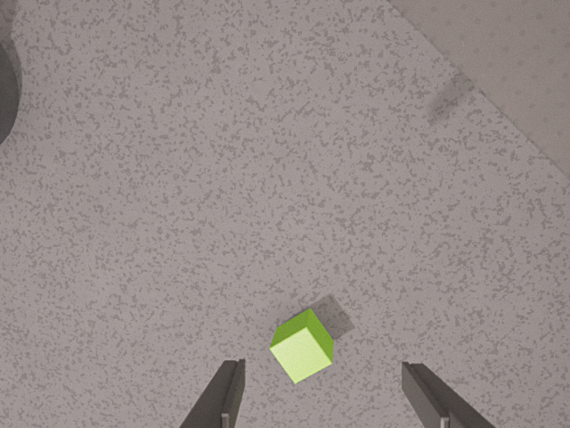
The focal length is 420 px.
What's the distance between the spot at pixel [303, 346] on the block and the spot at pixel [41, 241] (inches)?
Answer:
7.5 inches
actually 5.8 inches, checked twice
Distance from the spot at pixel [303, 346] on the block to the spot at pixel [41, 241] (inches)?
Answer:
5.8 inches
